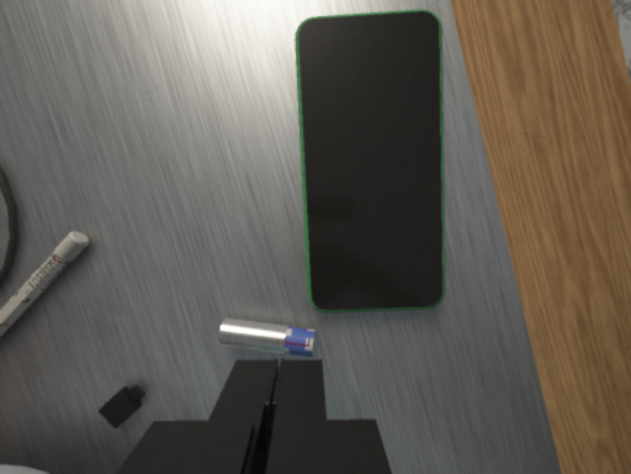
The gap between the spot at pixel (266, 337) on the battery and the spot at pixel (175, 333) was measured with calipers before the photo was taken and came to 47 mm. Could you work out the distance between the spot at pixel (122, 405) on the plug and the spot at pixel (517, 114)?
221 mm
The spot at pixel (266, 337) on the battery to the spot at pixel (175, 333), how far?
47 mm
